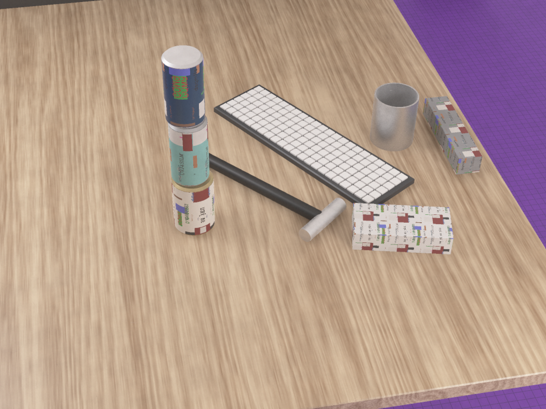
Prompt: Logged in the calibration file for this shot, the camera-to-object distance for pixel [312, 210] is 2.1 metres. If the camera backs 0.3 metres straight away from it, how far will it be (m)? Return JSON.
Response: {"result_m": 2.4}

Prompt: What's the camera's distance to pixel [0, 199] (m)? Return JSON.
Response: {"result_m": 2.16}

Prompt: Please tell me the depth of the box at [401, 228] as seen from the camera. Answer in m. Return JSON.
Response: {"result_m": 2.03}

